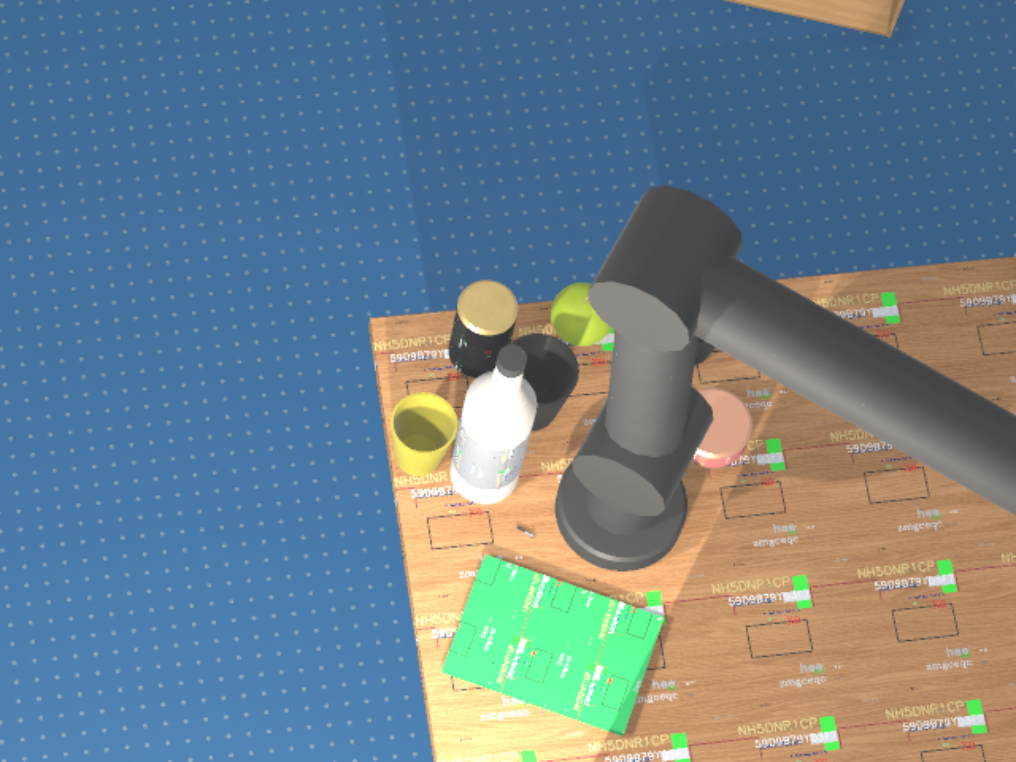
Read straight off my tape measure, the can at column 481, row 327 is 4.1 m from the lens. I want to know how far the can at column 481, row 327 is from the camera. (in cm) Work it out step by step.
Distance ≈ 410.0 cm (given)
There's nothing to calculate: the depth is 410.0 cm.
